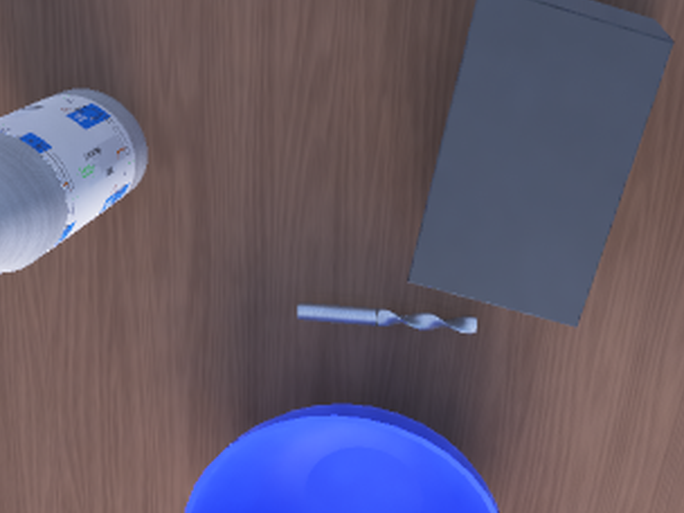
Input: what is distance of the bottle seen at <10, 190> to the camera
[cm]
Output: 37.4 cm
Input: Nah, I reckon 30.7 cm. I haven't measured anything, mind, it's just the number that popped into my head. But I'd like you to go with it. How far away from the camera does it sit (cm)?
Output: 37.4 cm
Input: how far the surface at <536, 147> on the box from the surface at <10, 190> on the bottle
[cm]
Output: 18.9 cm
